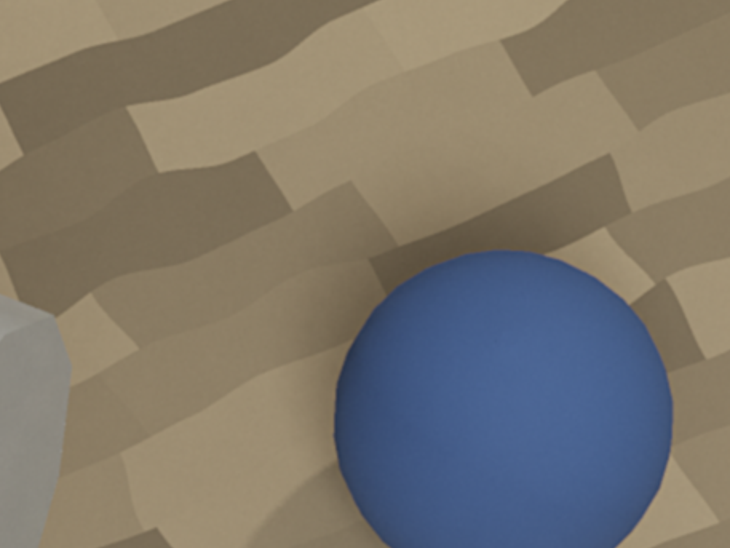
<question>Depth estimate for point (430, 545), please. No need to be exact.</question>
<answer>It's roughly 78 centimetres from the lens.</answer>
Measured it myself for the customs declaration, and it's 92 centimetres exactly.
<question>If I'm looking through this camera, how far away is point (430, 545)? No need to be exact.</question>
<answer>92 centimetres from the camera.</answer>
